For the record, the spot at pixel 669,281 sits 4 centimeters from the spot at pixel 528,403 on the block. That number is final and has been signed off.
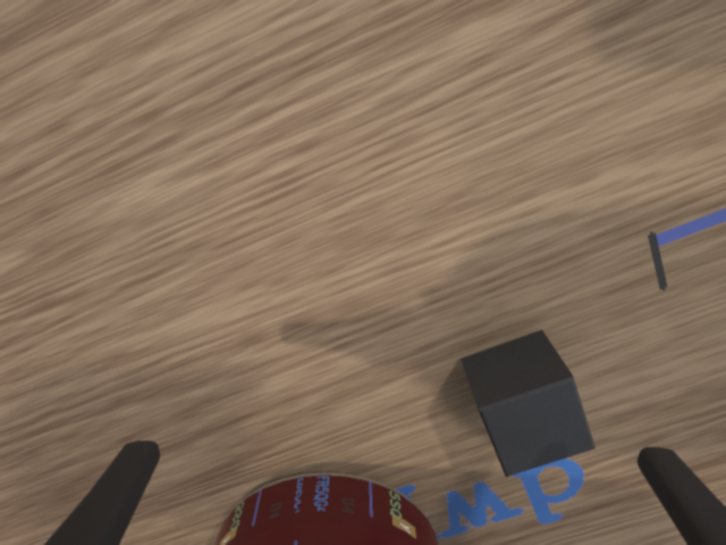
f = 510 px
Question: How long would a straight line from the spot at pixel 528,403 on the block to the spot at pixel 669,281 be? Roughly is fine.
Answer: 4 centimeters

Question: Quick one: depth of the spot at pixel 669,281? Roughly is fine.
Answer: 10 centimeters

